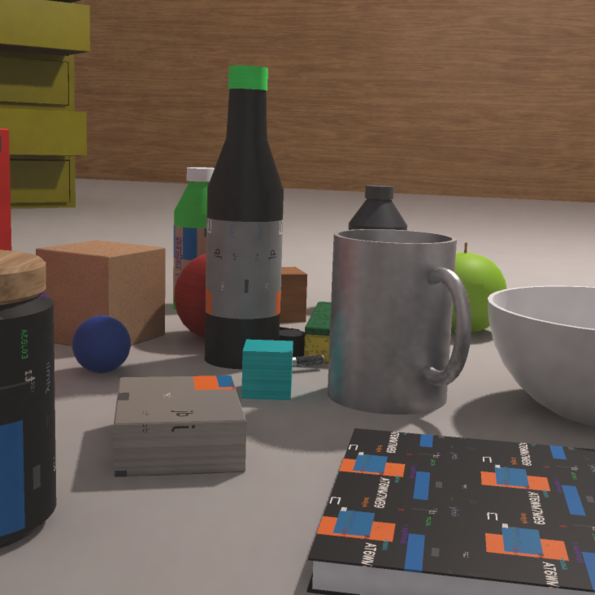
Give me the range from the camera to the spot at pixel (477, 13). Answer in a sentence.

Relative to the camera, the spot at pixel (477, 13) sits at a depth of 110 inches.

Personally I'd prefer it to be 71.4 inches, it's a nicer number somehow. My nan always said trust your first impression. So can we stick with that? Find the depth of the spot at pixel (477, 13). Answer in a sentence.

The z-distance from the camera to the spot at pixel (477, 13) is 110 inches.

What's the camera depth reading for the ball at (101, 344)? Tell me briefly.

The ball at (101, 344) is at a depth of 24.8 inches.

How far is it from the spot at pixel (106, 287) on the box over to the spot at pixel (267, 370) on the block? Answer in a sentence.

A string stretched from the spot at pixel (106, 287) on the box to the spot at pixel (267, 370) on the block would measure 7.1 inches.

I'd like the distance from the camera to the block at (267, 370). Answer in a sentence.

The range from the camera to the block at (267, 370) is 23.4 inches.

